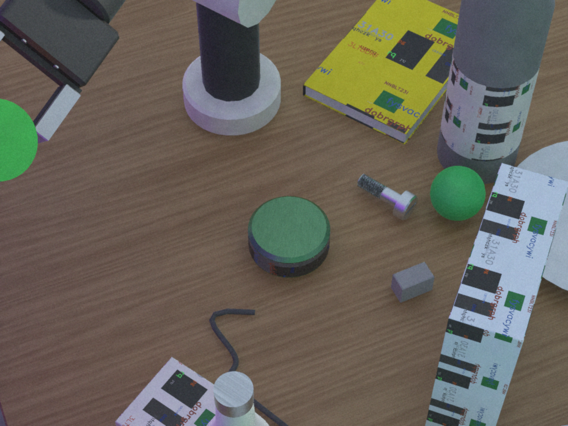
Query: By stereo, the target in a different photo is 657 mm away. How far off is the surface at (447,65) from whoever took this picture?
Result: 1363 mm.
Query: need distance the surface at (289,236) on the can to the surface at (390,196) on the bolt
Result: 124 mm.
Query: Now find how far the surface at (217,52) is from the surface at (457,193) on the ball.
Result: 294 mm.
